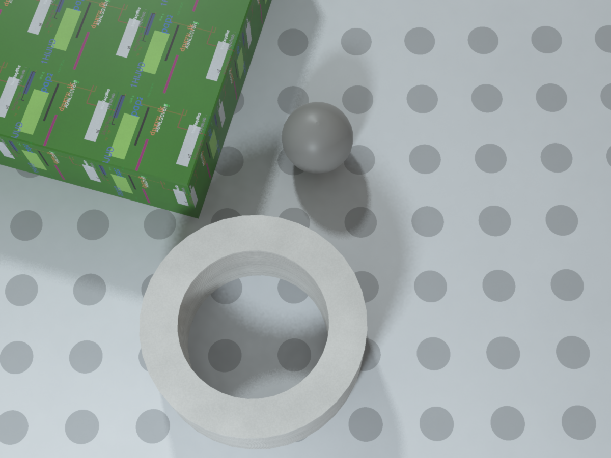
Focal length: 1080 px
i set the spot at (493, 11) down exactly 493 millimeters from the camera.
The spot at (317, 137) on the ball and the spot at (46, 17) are 123 millimeters apart.
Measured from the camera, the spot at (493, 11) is 493 millimeters away.
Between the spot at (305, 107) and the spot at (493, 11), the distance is 107 millimeters.
